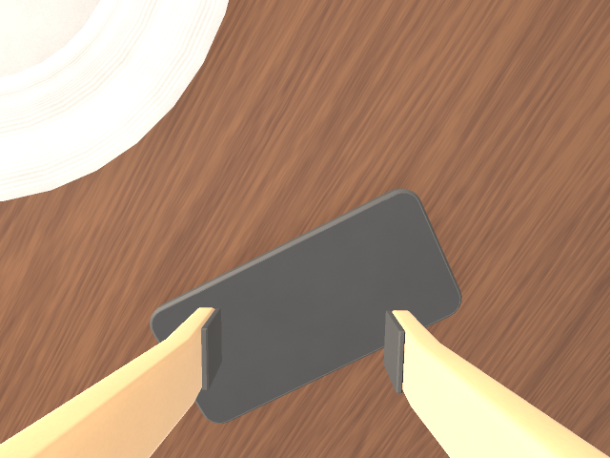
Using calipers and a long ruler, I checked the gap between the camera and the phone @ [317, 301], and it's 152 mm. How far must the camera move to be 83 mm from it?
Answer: Going by the figure you gave, it's 69 mm.
